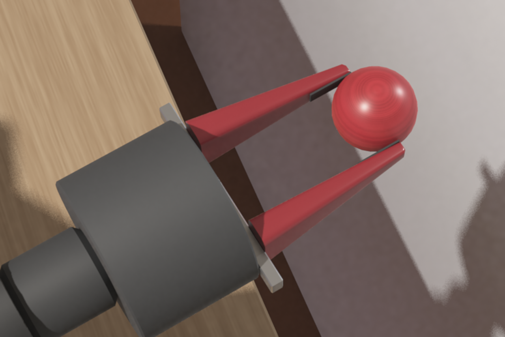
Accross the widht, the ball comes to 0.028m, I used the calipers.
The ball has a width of 0.028m.
